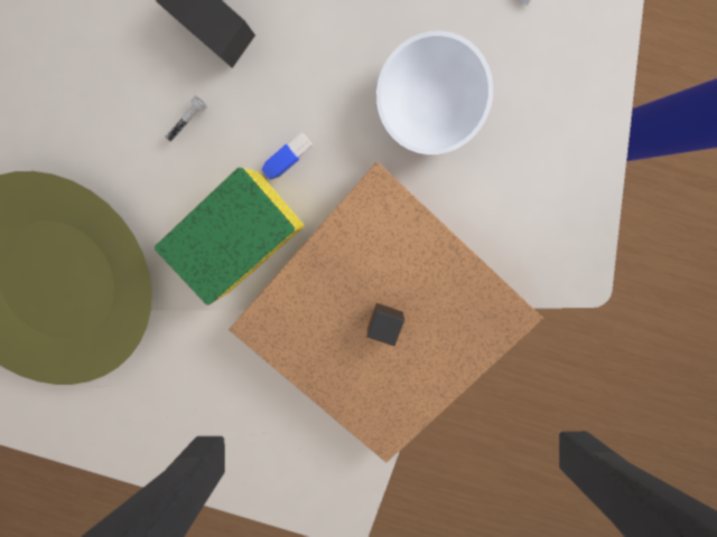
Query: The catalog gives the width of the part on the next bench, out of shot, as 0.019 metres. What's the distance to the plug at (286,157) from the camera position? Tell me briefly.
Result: 0.28 metres or so.
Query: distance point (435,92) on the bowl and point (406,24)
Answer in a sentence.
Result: I get 0.05 metres.
